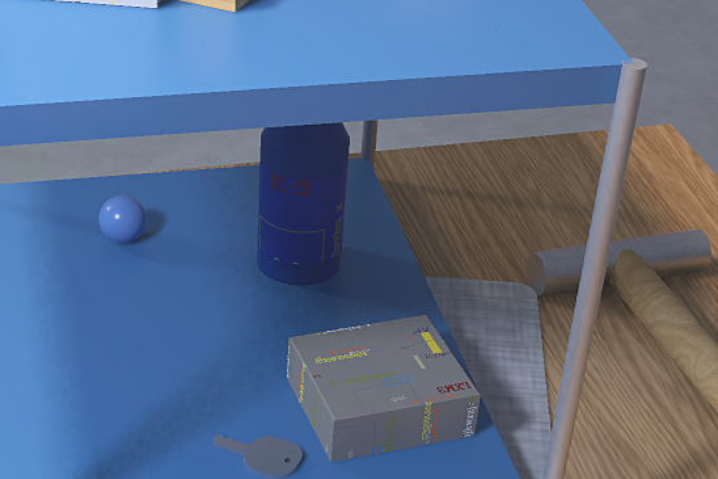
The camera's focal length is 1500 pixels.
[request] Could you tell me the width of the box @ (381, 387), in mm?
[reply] 86 mm
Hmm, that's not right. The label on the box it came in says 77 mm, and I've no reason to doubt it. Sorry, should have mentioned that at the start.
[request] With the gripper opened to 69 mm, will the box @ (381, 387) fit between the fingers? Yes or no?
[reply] No
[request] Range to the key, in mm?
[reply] 690 mm
